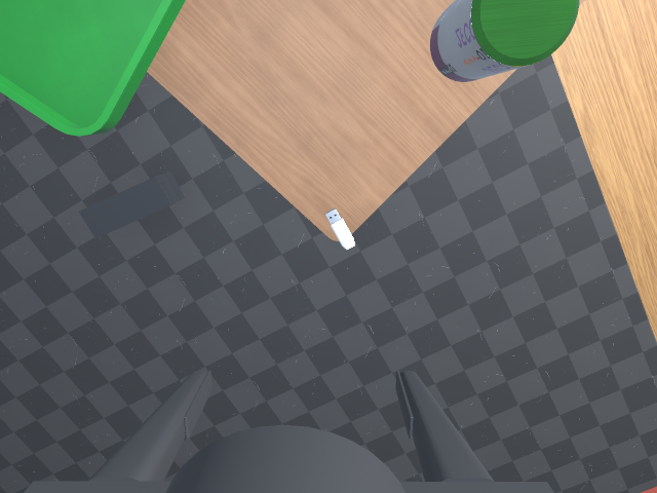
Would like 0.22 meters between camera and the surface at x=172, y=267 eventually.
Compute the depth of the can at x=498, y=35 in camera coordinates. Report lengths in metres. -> 0.254
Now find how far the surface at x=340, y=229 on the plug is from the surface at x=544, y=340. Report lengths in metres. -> 0.263
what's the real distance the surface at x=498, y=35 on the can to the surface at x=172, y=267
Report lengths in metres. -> 0.36
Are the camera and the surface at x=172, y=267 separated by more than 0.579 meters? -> no
